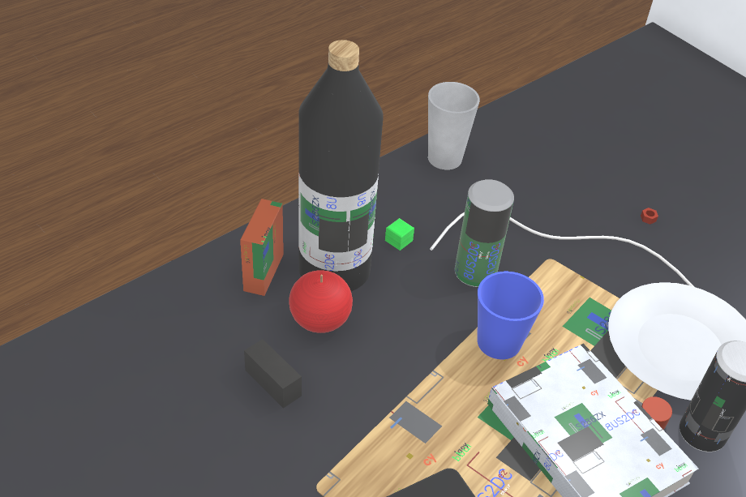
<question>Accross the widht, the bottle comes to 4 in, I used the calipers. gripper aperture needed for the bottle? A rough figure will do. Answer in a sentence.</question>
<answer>The width across the bottle works out to 4 in.</answer>
